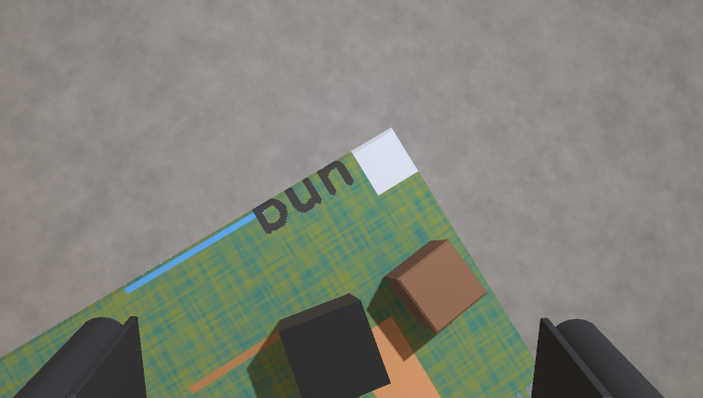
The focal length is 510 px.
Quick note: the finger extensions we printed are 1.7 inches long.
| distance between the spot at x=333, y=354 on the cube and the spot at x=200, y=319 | 2.7 inches |
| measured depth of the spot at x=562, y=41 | 42 inches |
